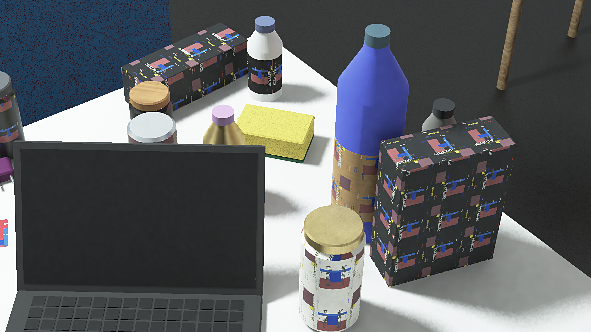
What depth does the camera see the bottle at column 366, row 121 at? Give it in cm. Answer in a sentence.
The z-distance from the camera to the bottle at column 366, row 121 is 117.2 centimetres.
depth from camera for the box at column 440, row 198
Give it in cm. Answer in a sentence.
In camera coordinates, the box at column 440, row 198 has a depth of 117.3 centimetres.
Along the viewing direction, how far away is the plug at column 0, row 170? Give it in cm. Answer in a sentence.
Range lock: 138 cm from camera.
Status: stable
In camera coordinates, the plug at column 0, row 170 has a depth of 138 centimetres.
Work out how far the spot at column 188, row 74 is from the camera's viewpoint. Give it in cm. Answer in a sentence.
The distance from the camera to the spot at column 188, row 74 is 150.1 centimetres.
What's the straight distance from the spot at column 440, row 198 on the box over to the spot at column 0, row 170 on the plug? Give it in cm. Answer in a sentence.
The direct distance between the spot at column 440, row 198 on the box and the spot at column 0, row 170 on the plug works out to 63.3 centimetres.
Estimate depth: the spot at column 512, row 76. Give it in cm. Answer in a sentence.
The camera sees the spot at column 512, row 76 at a depth of 279.5 centimetres.
